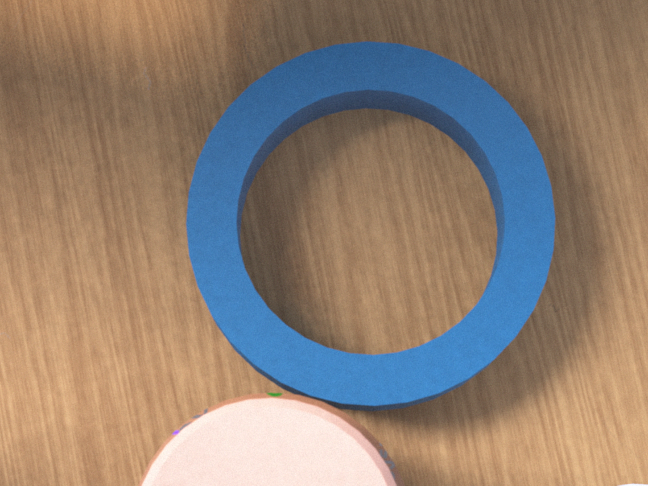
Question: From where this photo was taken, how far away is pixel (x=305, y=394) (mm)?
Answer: 531 millimeters.

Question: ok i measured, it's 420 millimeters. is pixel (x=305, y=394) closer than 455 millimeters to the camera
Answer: Yes.

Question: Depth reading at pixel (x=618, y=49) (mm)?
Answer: 449 millimeters.

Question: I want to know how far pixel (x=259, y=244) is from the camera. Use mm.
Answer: 442 millimeters.

